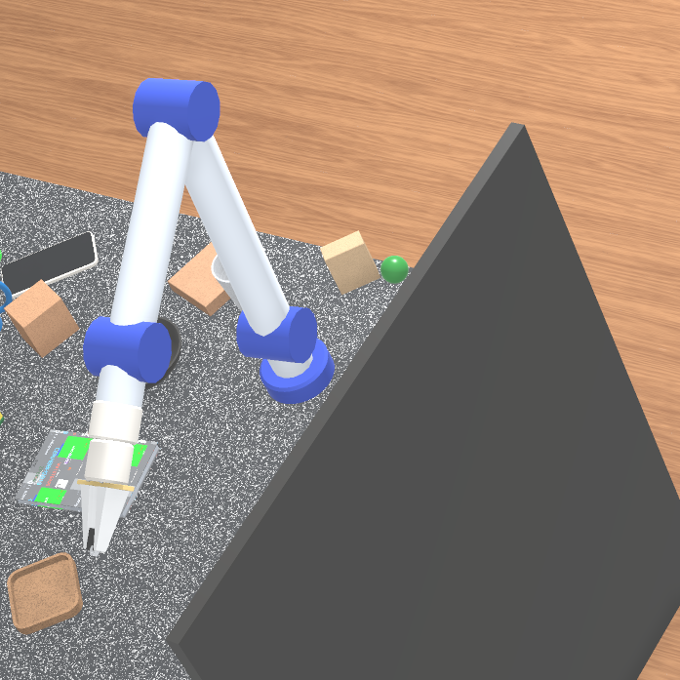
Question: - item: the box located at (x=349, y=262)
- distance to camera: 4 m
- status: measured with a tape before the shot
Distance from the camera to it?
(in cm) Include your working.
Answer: Distance from the camera ≈ 400.0 cm (from the question)
So the depth is 400.0 cm.
